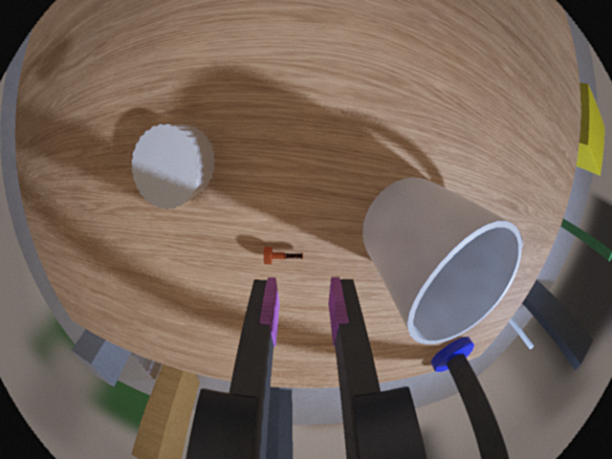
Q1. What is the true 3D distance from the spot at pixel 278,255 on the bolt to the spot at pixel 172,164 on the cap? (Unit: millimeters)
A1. 103

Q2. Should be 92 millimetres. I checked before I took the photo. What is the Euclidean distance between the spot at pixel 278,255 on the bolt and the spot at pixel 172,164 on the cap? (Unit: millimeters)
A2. 92

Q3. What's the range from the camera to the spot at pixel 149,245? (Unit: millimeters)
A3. 149

